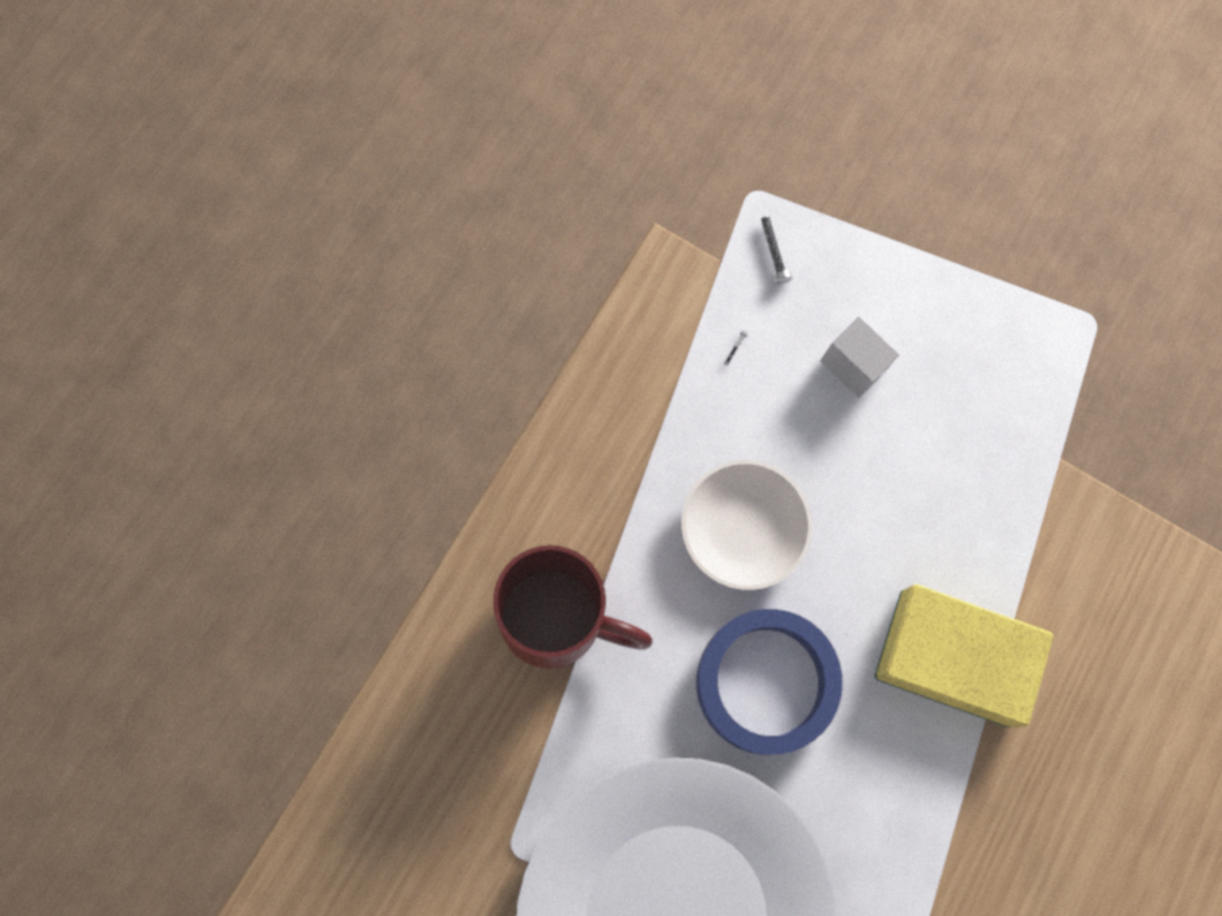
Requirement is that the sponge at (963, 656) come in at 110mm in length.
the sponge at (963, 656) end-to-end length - 113mm
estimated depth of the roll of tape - 874mm
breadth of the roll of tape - 103mm
